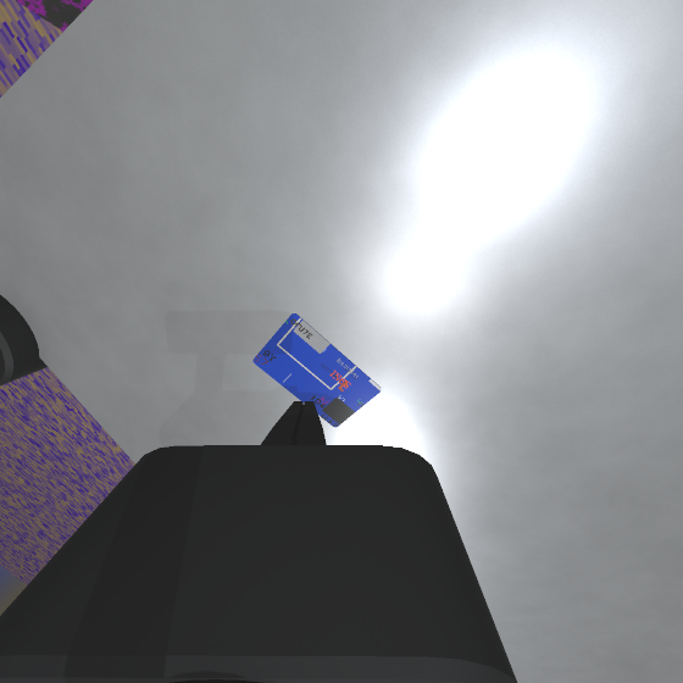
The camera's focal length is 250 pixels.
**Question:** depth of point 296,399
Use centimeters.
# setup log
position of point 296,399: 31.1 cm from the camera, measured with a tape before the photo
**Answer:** The depth is 31.1 cm.

